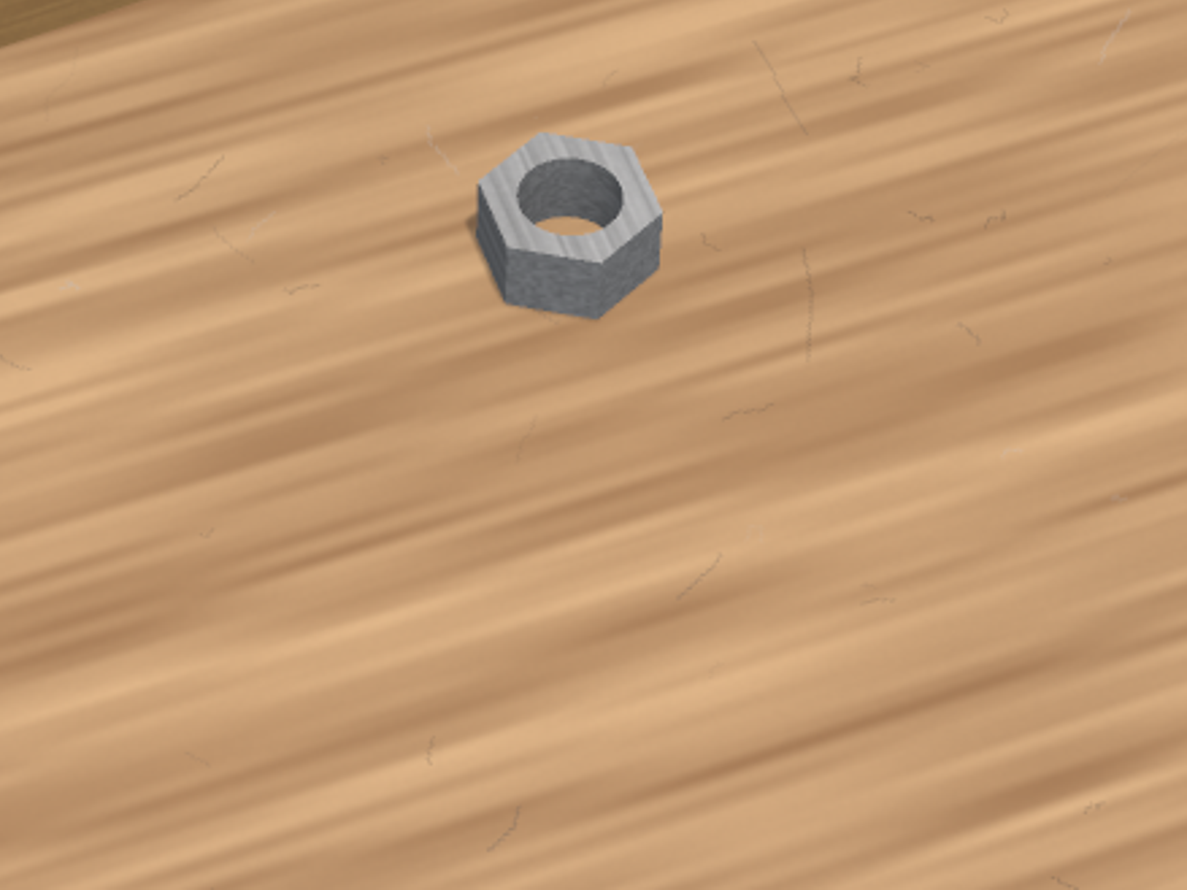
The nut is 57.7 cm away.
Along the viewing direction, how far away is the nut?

57.7 cm

